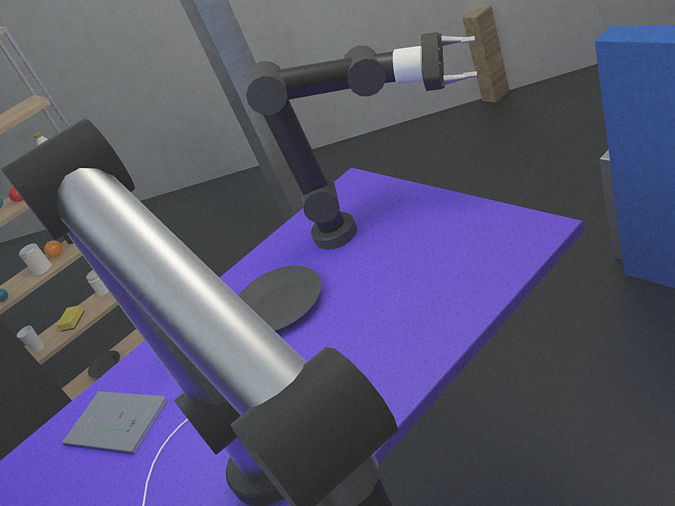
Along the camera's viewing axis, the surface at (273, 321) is 146.9 centimetres out.
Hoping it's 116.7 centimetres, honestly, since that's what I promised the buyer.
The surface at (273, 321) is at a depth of 146.9 centimetres.
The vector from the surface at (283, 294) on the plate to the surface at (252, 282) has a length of 9.2 centimetres.
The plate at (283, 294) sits 153.1 centimetres from the camera.
